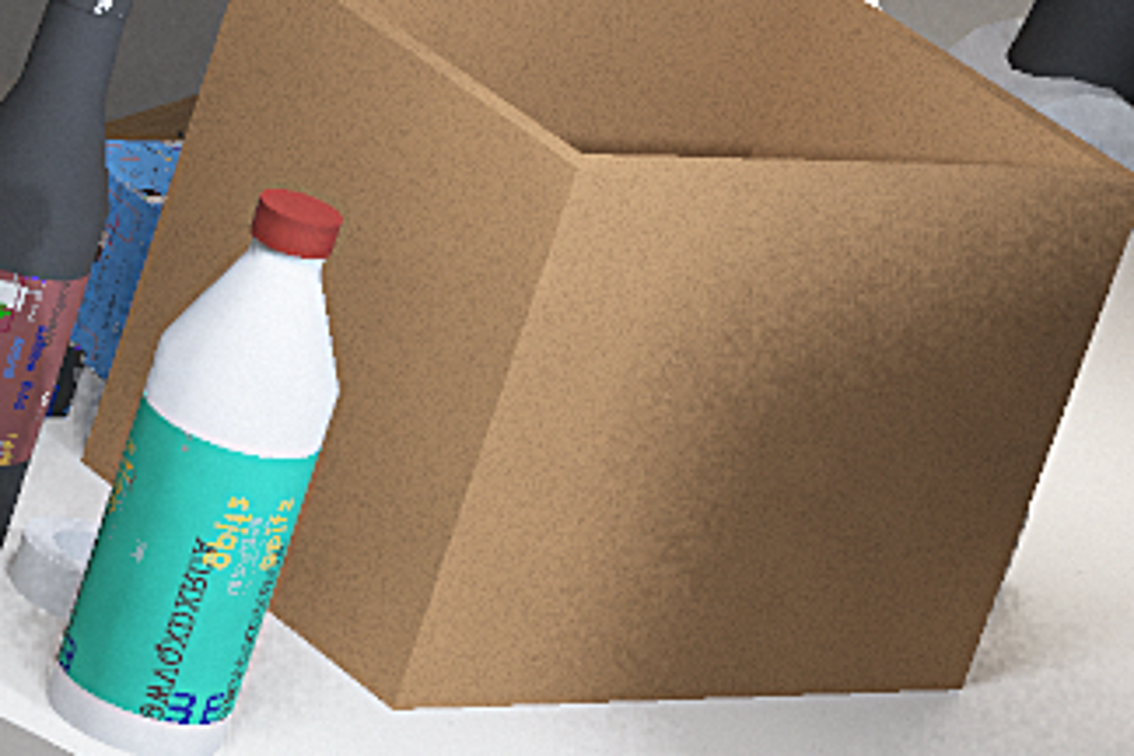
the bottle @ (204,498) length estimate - 21 cm
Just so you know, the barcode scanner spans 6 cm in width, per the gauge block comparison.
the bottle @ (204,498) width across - 6 cm
